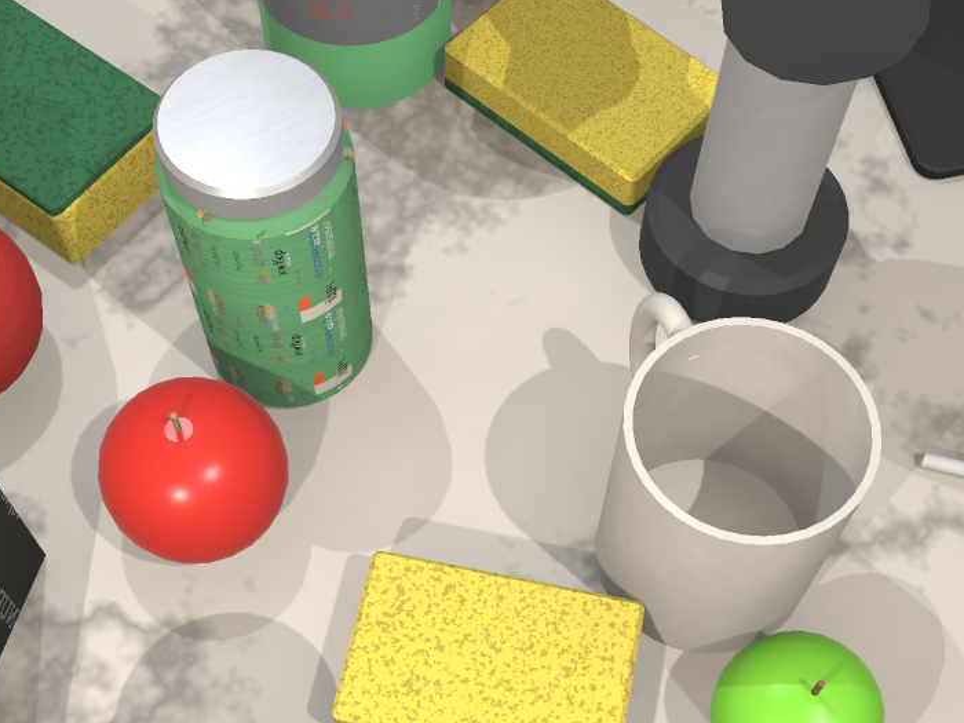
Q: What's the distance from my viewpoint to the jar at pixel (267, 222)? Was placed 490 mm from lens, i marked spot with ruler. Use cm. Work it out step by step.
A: Depth = 49.0 cm (as stated)
There's nothing to calculate: the depth is 49.0 cm.
